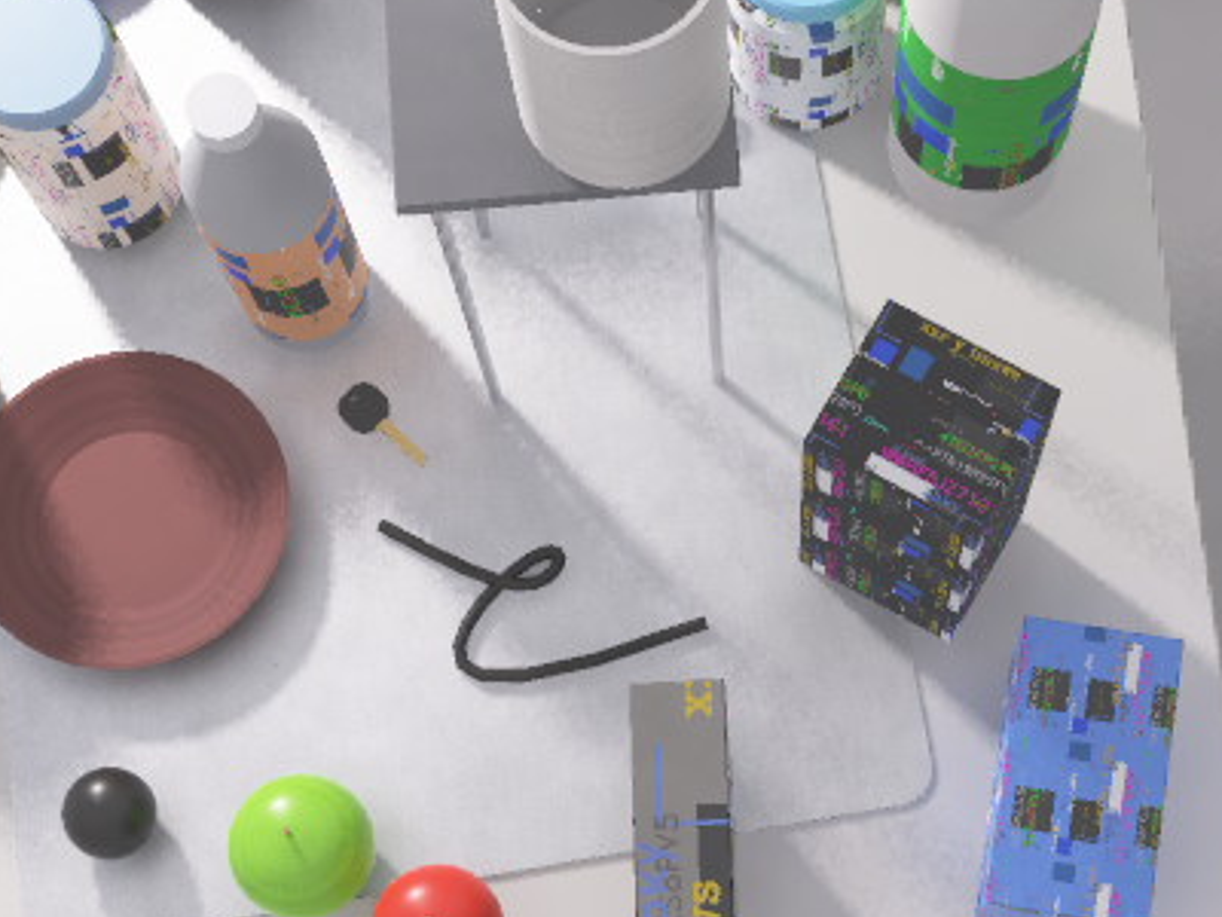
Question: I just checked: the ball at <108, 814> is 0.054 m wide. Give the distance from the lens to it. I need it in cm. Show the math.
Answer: Real size ≈ 5.4 cm (given)
Endpoints: (76, 846), (143, 779)
Size in pixels = sqrt((143 - 76)^2 + (846 - 779)^2) = 95 px
Focal length ≈ 2510 px
Distance from the camera = focal length * real size / size in pixels = 2510 * 5.4 / 95 = 142.7 cm
